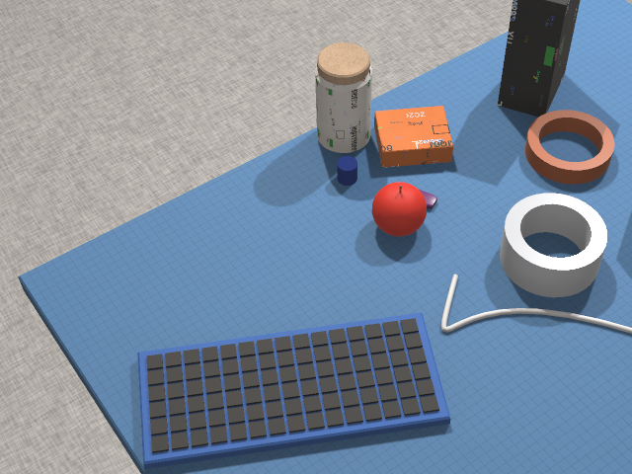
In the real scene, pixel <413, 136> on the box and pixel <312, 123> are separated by 119.7cm, point to point.
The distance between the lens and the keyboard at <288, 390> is 103.8cm.
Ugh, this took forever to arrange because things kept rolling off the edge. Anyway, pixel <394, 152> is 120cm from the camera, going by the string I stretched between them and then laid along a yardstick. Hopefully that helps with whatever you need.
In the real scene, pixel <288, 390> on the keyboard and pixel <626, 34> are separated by 69.8cm, point to point.
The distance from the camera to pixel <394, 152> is 120cm.
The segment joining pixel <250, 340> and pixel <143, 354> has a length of 10.8cm.
